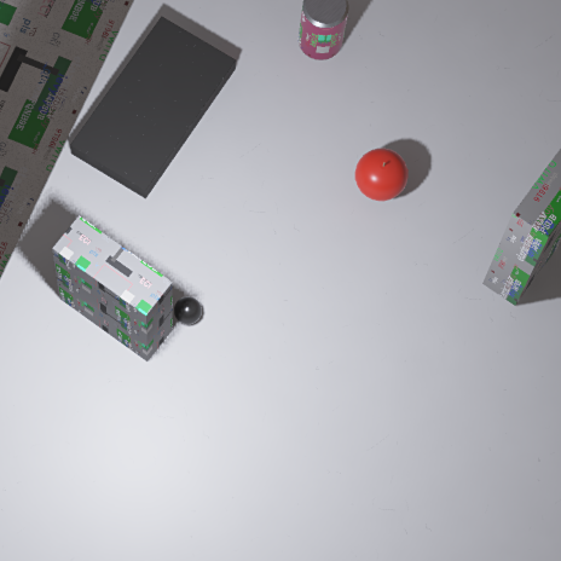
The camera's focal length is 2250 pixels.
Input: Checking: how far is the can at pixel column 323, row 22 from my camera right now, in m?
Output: Approx. 3.2 meters.
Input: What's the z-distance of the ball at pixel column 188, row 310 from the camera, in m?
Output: Approx. 3.15 meters.
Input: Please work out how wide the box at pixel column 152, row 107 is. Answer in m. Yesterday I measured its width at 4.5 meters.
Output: It looks closer to 0.13 meters, so I'd double-check that 4.5 meters.
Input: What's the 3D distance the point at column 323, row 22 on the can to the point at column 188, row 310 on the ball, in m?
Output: Approx. 0.45 meters.
